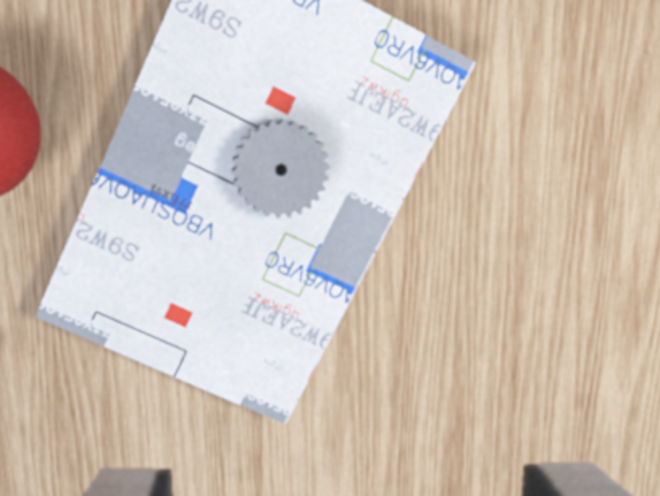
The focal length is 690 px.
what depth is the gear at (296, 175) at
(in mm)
339
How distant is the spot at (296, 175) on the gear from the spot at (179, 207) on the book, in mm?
64
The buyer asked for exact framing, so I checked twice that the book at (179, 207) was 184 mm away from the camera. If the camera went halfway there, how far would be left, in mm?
92
